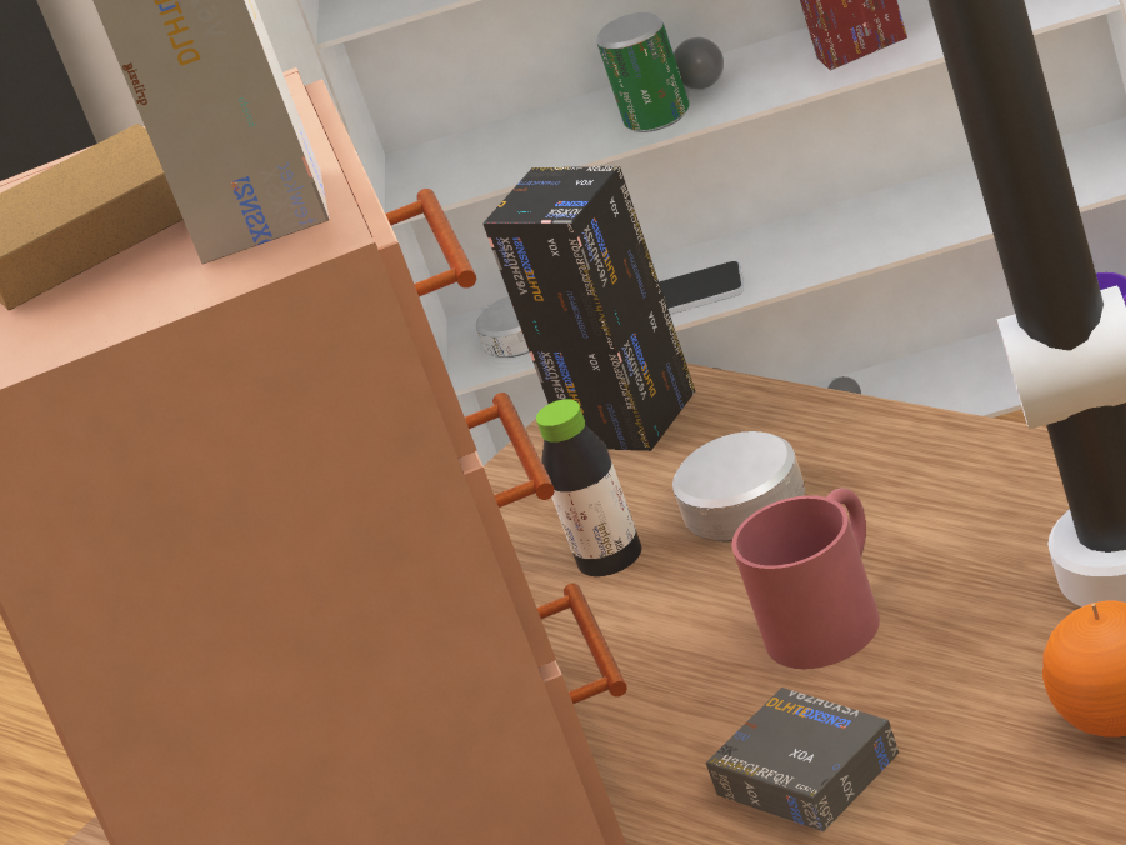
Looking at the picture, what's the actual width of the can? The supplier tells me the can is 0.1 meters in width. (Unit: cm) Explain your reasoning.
Actual span ≈ 10.0 cm, as given
Answer: 10.0 cm
